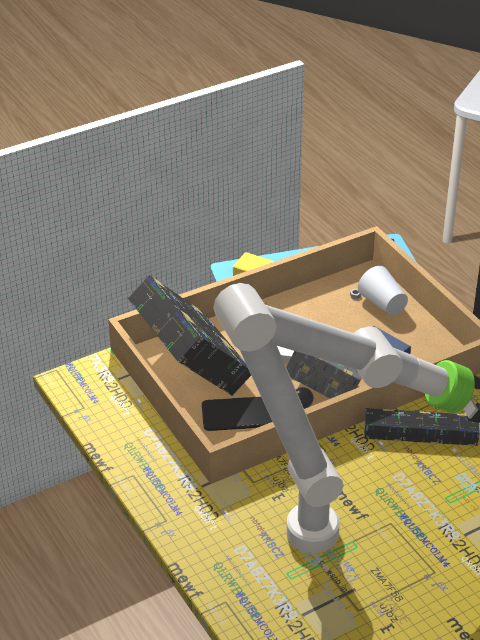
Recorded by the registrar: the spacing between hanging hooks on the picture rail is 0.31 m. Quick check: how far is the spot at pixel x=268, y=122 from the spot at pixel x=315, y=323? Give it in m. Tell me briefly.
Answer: 1.08 m
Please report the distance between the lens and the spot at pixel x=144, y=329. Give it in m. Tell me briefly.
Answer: The spot at pixel x=144, y=329 sits about 2.53 m away.
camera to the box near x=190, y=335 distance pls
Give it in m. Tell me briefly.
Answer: About 2.32 m from the camera.
